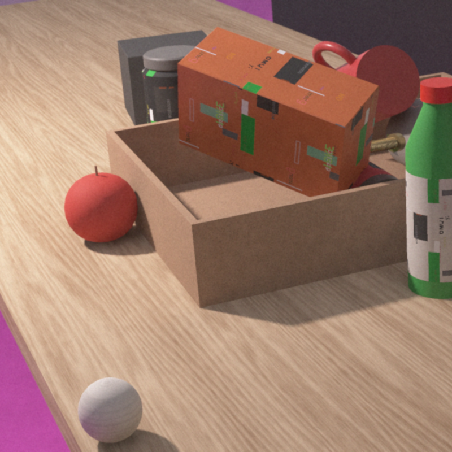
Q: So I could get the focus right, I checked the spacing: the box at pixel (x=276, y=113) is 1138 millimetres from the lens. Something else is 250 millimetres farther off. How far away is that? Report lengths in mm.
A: That comes to 1388 millimetres.
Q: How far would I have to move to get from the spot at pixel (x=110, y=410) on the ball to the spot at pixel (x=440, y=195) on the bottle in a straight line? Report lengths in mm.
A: Taking depth into account, the spot at pixel (x=110, y=410) on the ball and the spot at pixel (x=440, y=195) on the bottle are 381 millimetres apart.
